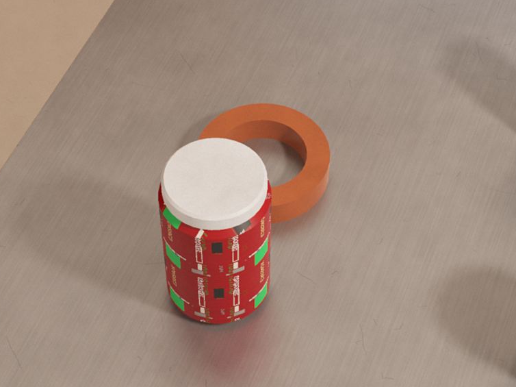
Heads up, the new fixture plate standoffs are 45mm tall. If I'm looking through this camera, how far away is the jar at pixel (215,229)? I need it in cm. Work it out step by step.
Actual span ≈ 8.0 cm
Edge pixels: (161, 230), (270, 230)
Span in the image = 270 − 161 = 109 px
Focal length ≈ 1210 px
Distance = focal length × actual span ÷ span in the image = 1210 × 8.0 ÷ 109 = 88.8 cm
